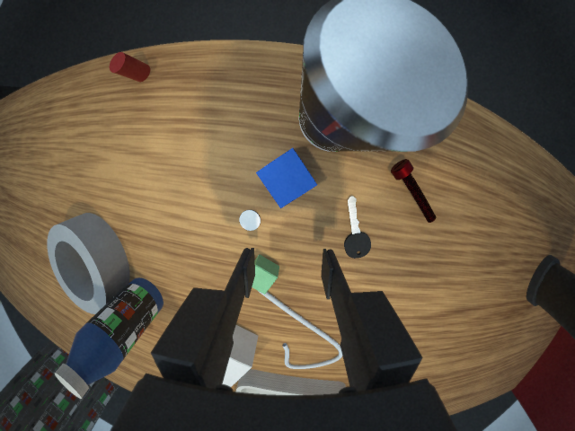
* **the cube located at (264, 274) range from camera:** 189 millimeters
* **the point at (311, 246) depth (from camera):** 204 millimeters
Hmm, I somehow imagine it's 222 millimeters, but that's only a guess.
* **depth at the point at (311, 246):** 204 millimeters
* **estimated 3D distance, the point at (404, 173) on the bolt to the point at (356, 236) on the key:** 69 millimeters
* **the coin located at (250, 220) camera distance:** 198 millimeters
